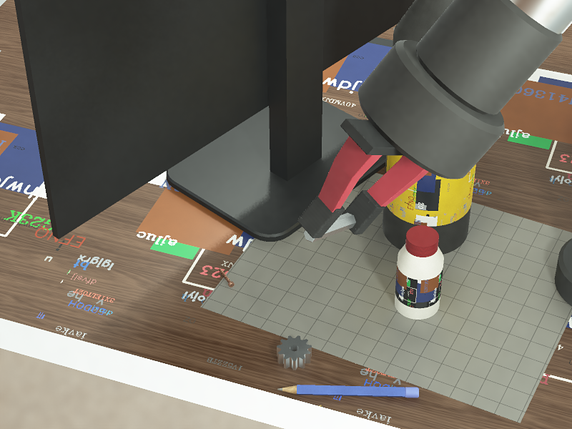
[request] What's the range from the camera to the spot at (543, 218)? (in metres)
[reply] 1.339 metres
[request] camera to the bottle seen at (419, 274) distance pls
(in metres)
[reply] 1.19 metres
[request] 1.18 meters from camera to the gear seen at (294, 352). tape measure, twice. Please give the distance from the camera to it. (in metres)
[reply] 1.18 metres
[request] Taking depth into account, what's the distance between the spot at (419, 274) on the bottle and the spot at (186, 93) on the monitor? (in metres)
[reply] 0.277 metres
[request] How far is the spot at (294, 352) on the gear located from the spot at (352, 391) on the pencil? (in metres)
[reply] 0.067 metres
